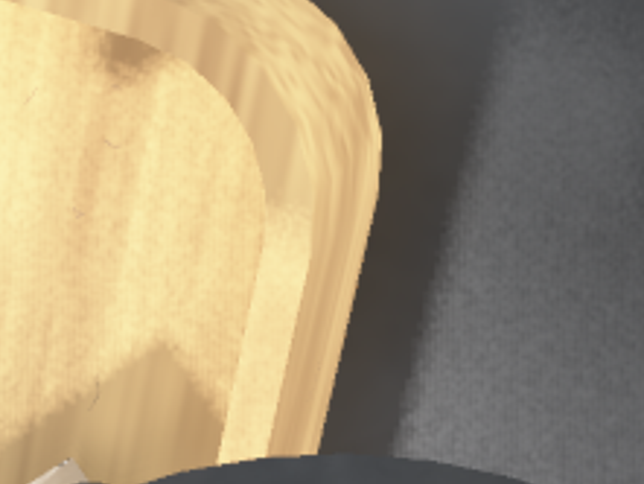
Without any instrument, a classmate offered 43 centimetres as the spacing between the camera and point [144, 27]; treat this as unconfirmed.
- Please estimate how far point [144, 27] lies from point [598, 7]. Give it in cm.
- 4.6 centimetres.
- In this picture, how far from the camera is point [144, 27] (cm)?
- 15.4 centimetres.
